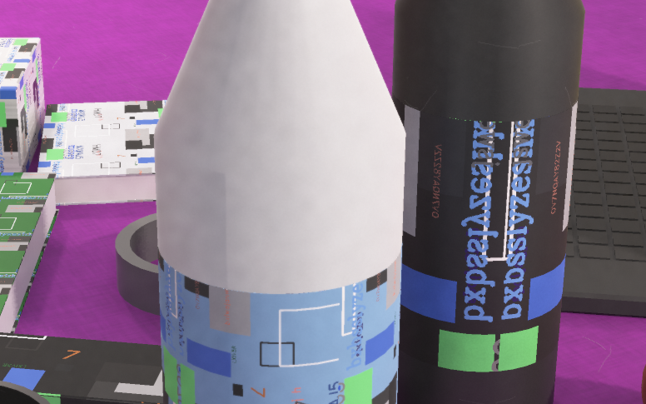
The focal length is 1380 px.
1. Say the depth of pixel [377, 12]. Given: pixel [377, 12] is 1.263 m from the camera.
1.263 m
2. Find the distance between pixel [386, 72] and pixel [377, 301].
0.696 m
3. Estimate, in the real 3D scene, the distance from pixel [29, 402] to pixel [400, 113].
0.19 m
